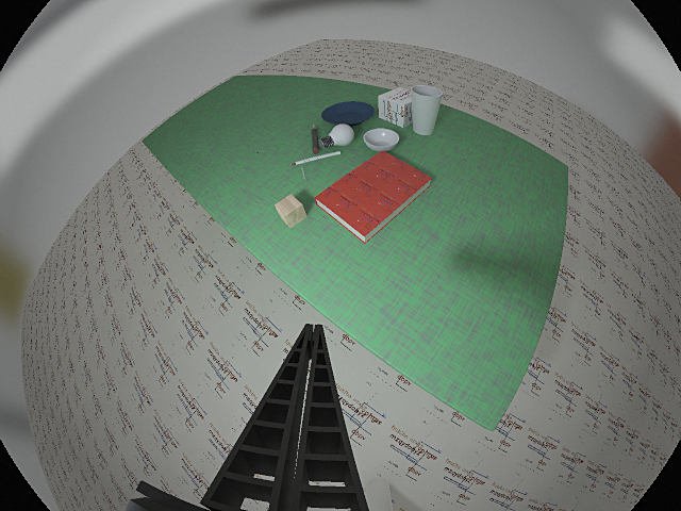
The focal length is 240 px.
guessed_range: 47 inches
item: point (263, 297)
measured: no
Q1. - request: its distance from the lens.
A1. It's 44 inches away.

